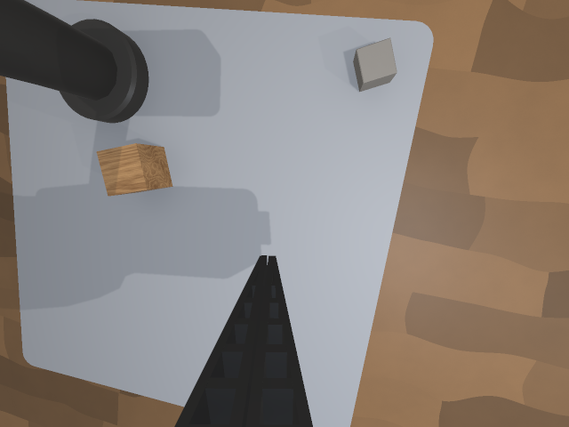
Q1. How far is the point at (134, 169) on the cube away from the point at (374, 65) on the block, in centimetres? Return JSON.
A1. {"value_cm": 22.1}

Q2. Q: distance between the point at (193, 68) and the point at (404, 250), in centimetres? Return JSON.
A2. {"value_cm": 26.8}

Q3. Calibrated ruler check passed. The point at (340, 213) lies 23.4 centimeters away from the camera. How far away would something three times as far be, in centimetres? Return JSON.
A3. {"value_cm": 70.2}

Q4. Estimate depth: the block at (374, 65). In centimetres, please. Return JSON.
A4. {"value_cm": 18.9}

